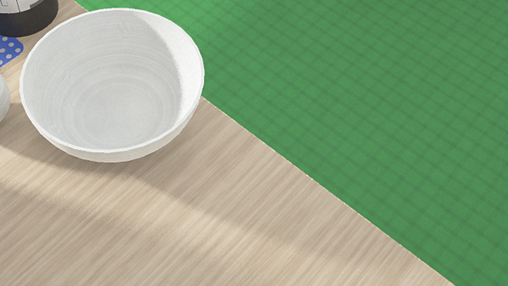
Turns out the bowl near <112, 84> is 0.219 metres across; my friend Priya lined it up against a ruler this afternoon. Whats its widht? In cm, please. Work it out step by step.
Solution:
True size = 21.9 cm (given)
No estimate is needed, so the answer is 21.9 cm.
